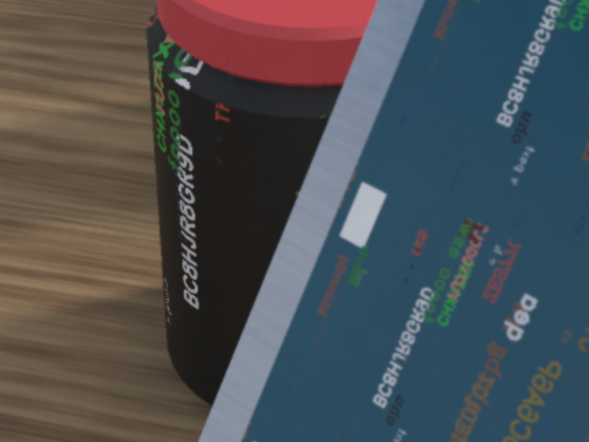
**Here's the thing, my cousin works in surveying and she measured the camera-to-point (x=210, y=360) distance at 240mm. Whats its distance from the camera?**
240mm

